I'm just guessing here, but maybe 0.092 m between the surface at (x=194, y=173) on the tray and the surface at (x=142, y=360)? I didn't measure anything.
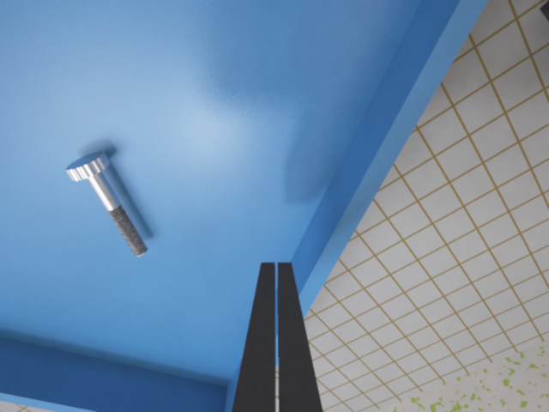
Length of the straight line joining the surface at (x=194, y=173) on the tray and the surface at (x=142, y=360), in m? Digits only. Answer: 0.118
